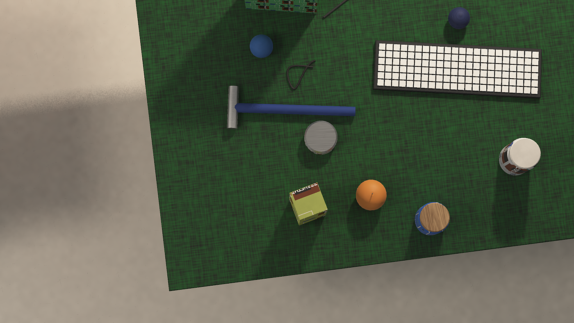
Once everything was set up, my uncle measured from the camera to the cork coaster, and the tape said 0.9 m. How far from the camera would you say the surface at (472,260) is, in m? 3.42 m
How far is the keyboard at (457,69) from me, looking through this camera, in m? 2.83 m
